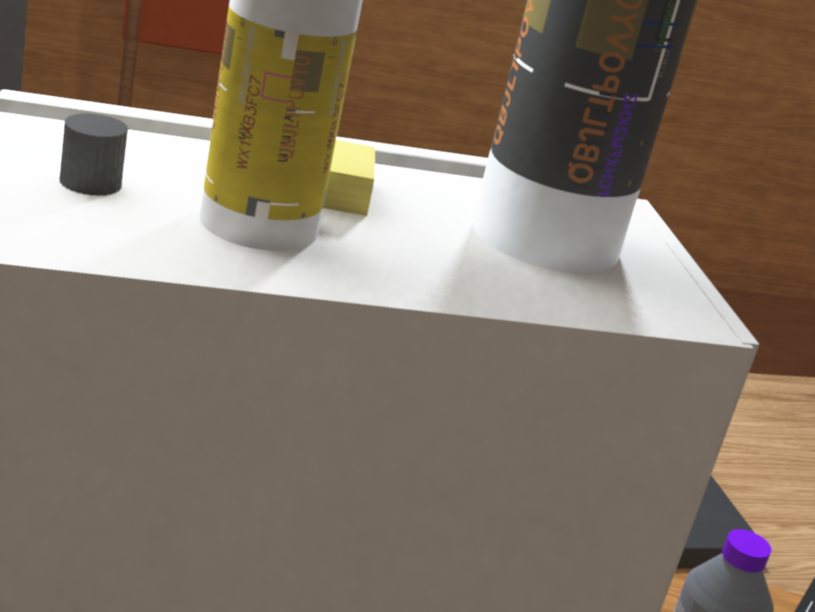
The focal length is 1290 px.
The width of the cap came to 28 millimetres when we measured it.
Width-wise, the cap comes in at 28 millimetres.
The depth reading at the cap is 587 millimetres.
